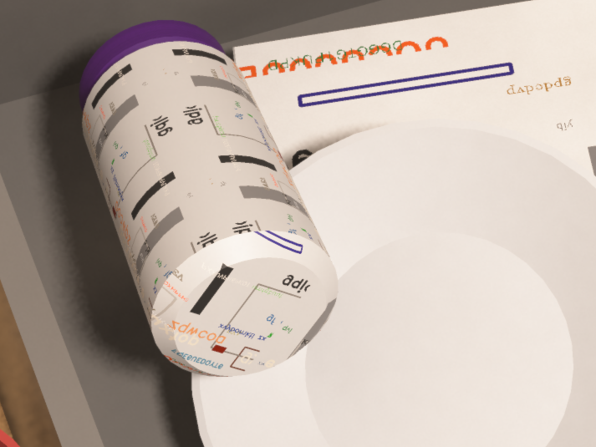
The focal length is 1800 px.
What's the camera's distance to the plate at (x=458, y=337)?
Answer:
About 0.647 meters.
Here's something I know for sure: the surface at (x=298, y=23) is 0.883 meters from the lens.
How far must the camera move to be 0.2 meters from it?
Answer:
That comes to 0.683 meters.
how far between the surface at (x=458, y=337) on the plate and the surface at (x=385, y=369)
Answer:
I get 0.031 meters.
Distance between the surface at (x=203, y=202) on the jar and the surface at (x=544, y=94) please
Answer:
I get 0.216 meters.
